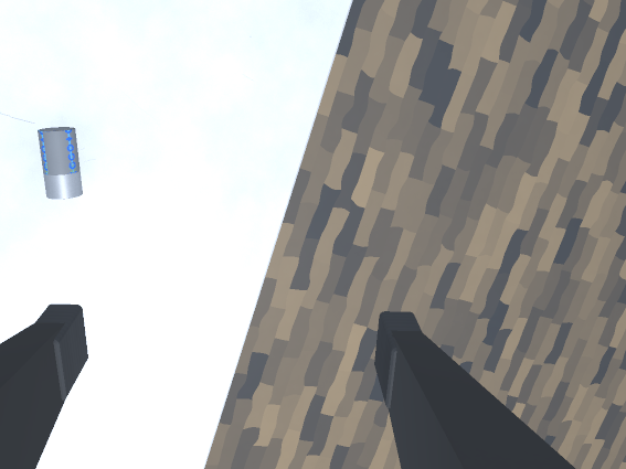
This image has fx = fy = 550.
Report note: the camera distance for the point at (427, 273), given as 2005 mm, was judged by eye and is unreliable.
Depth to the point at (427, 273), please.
I'd say 1454 mm.
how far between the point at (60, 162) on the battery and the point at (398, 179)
About 1045 mm apart.
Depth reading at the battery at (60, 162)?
Roughly 379 mm.
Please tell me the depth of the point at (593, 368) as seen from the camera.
Depth: 1746 mm.
